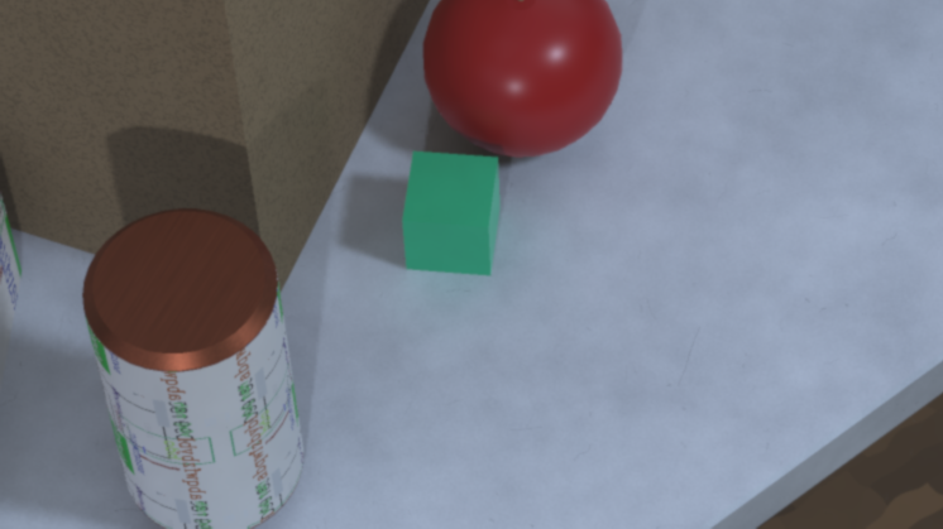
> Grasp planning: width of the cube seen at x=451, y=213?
3.7 cm
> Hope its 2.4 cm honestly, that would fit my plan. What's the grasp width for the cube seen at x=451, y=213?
3.7 cm
